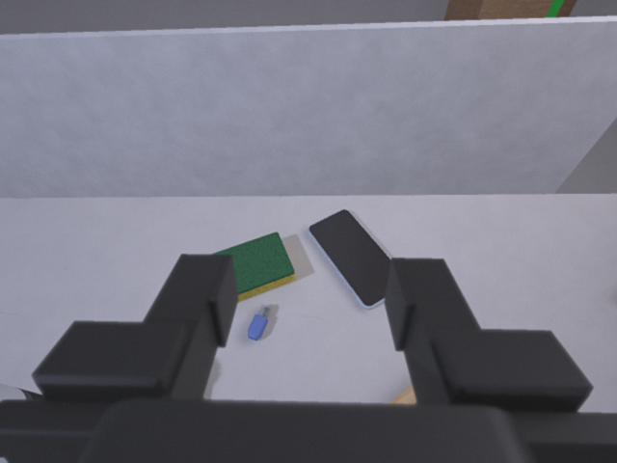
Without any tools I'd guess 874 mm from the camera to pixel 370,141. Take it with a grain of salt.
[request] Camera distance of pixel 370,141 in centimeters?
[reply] 81.5 cm
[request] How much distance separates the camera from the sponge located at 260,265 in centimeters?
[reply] 42.3 cm
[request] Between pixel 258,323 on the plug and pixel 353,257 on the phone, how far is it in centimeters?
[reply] 14.7 cm
